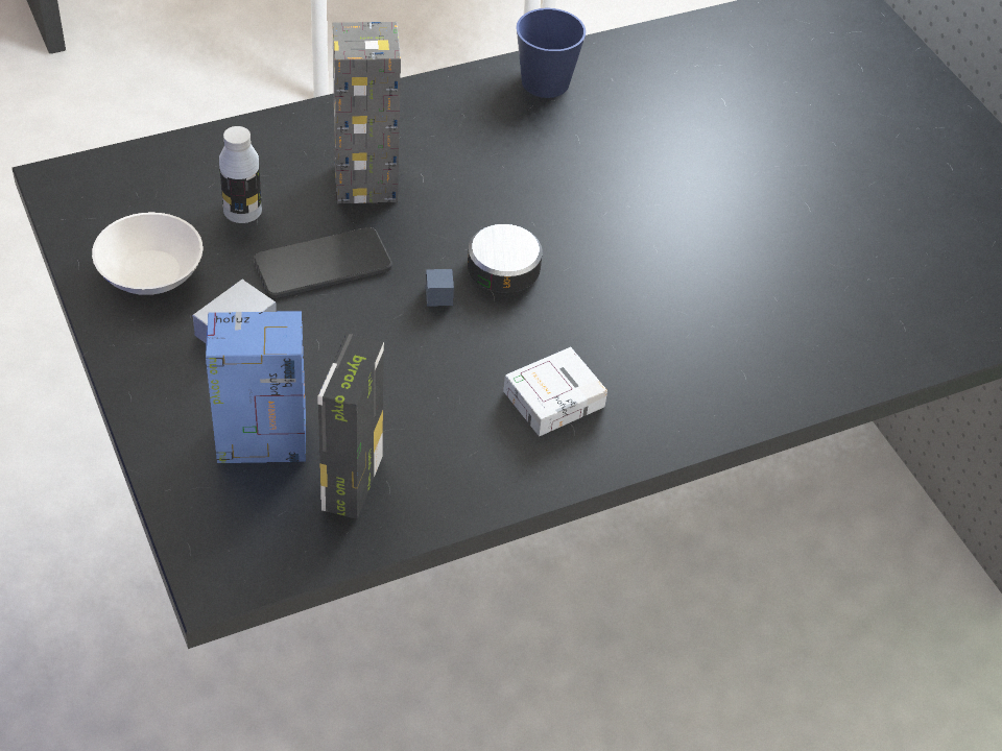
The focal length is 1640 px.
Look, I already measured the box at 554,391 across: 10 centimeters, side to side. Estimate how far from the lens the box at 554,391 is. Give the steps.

Physical size = 10.0 cm (as stated)
Edges: (516, 408), (593, 373)
Size in pixels = sqrt((593 - 516)**2 + (408 - 373)**2) = 85 px
Depth = focal length * physical size / size in pixels = 1640 * 10.0 / 85 = 192.9 cm
